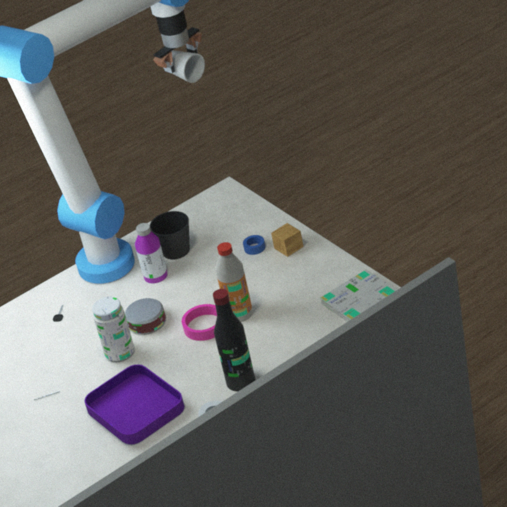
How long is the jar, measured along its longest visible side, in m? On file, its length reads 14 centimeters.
0.14 metres.
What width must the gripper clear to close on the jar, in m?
About 0.06 metres.
